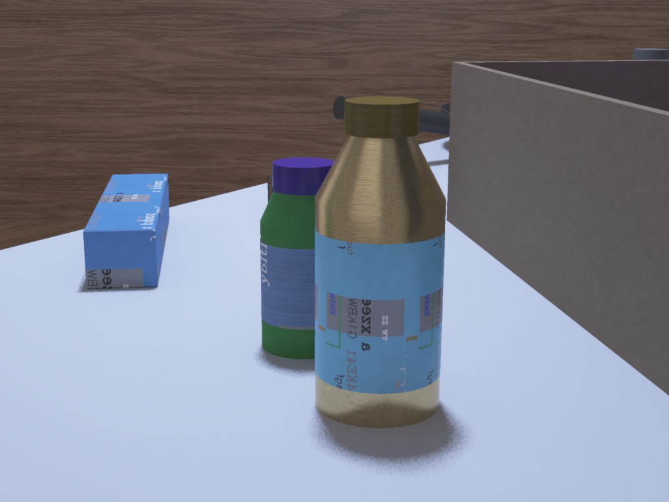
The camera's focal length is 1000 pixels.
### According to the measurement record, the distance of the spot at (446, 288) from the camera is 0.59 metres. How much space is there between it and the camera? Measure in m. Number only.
0.59

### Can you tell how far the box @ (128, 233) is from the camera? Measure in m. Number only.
0.579

